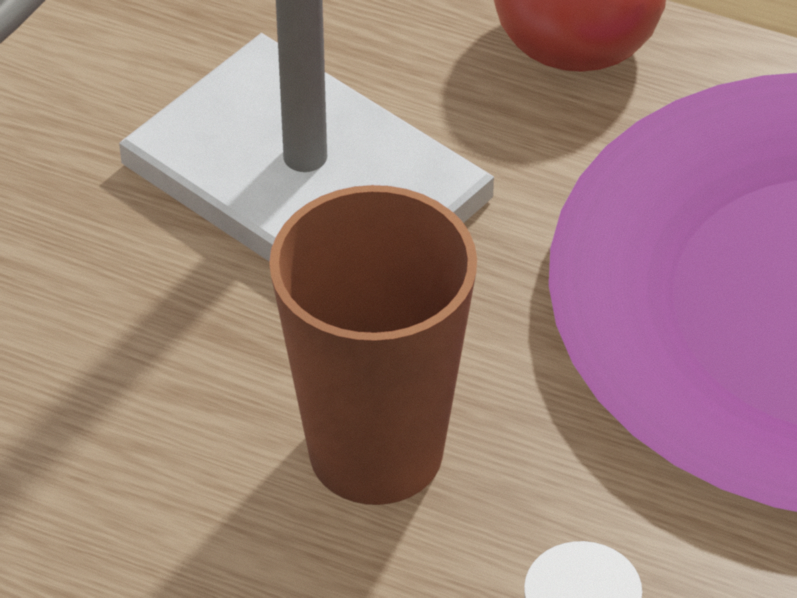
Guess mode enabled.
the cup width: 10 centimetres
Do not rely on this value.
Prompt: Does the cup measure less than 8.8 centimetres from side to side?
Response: yes

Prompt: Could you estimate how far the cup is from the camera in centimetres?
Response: 89.5 centimetres

